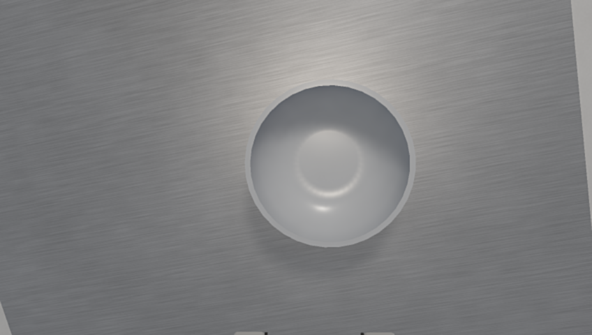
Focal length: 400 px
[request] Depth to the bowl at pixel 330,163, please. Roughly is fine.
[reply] Maybe 10 in.
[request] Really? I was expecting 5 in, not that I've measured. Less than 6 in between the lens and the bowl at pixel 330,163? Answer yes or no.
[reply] no
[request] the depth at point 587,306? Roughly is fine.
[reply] 10 in or so.
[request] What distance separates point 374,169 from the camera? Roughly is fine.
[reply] It's about 9 in away.
